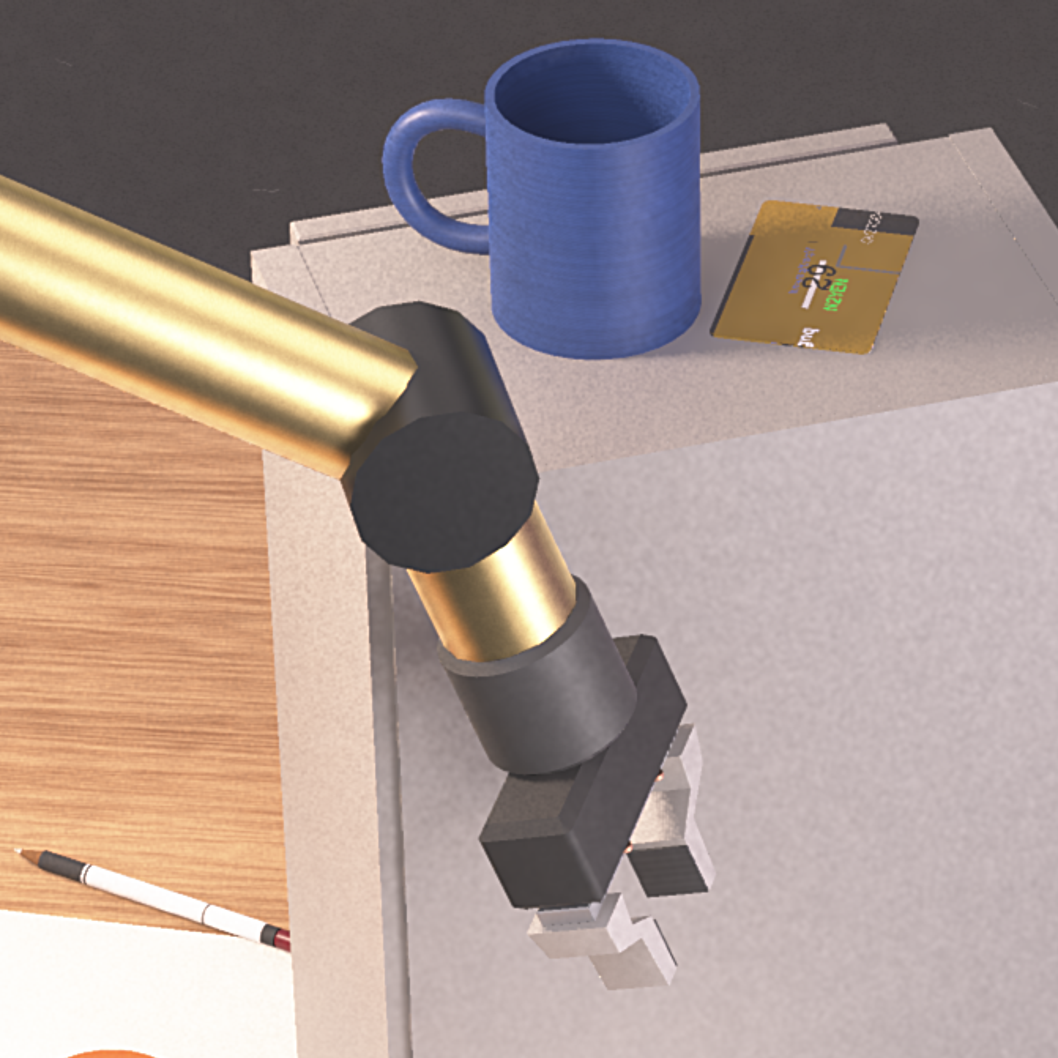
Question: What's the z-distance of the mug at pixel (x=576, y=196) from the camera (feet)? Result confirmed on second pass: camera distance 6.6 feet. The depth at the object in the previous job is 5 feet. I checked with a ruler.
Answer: 6.6 feet

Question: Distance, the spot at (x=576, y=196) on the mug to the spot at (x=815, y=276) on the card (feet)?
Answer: 0.4 feet

